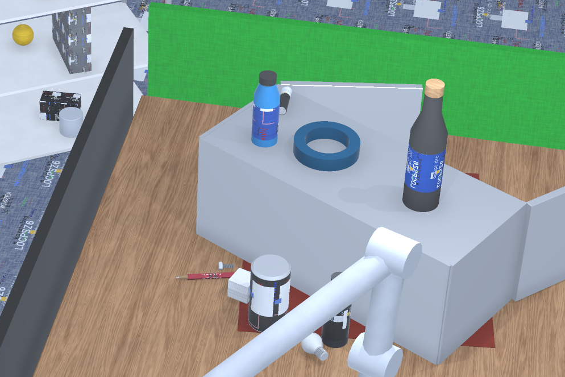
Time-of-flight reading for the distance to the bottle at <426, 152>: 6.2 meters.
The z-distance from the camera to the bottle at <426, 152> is 6.2 meters.
